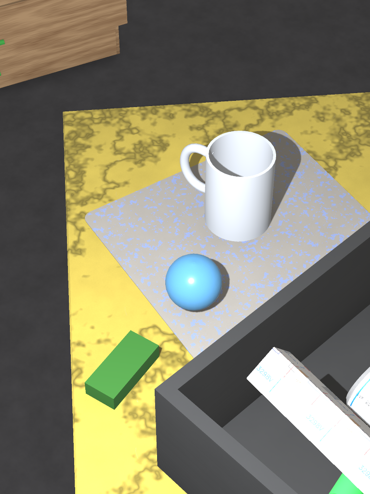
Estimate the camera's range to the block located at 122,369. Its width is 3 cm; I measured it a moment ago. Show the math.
True size = 3.0 cm (from the question)
Edges: (107, 356), (137, 382)
Apparent size = √((137 − 107)² + (382 − 356)²) = 40 px
Focal length ≈ 1100 px
Distance = focal length × true size ÷ apparent size = 1100 × 3.0 ÷ 40 = 82.5 cm
